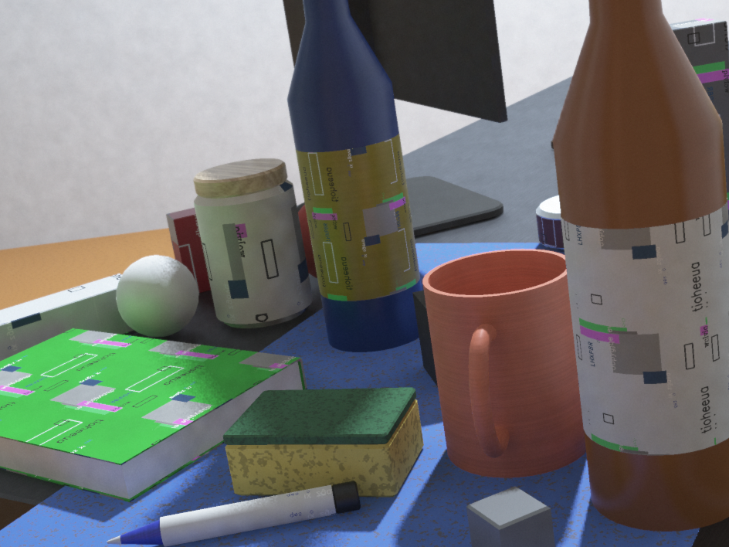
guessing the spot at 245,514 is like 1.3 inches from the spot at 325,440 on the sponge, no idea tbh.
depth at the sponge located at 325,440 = 24.3 inches.
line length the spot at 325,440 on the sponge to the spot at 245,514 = 2.2 inches.
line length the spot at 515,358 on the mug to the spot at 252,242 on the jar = 14 inches.
